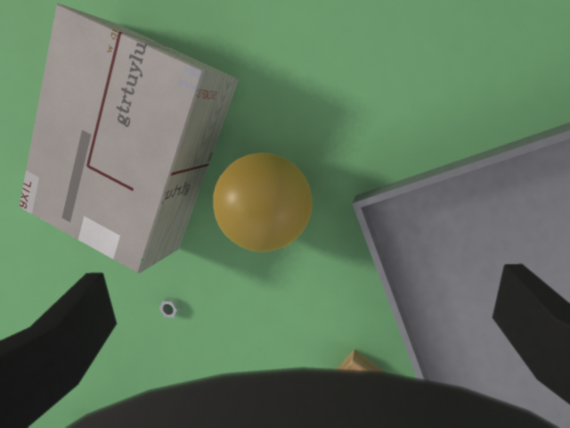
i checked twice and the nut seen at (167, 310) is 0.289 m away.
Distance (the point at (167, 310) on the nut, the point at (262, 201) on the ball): 0.146 m
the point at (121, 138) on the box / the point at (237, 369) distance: 0.183 m
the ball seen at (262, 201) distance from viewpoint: 0.193 m
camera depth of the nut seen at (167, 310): 0.289 m
